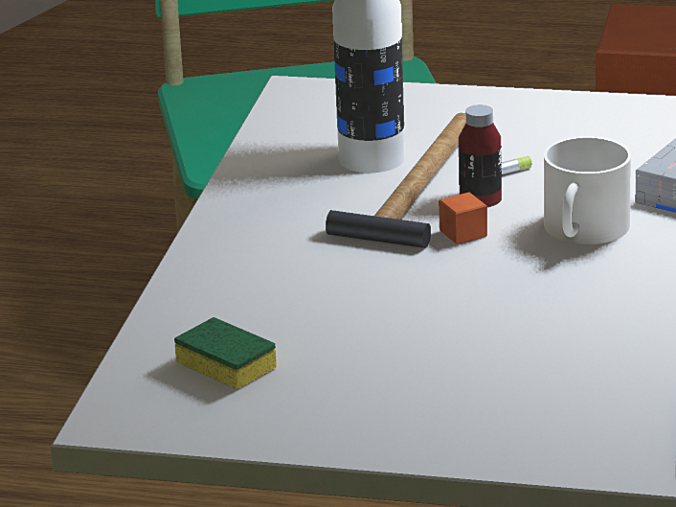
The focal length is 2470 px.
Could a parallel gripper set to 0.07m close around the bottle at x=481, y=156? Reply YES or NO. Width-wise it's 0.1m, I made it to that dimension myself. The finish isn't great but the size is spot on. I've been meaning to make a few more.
NO
